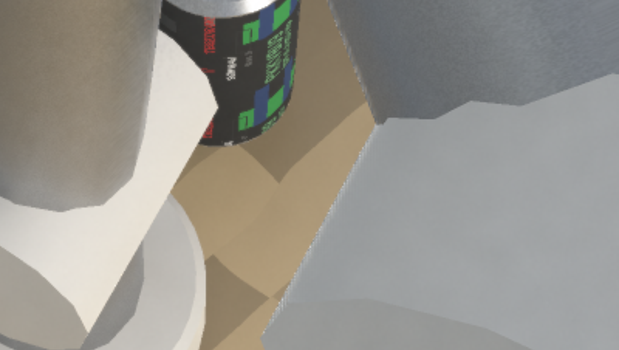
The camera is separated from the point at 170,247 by 37.5 inches.
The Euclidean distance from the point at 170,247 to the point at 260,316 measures 2.1 inches.
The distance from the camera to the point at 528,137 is 14.3 inches.
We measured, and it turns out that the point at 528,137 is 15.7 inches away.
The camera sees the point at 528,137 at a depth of 15.7 inches.
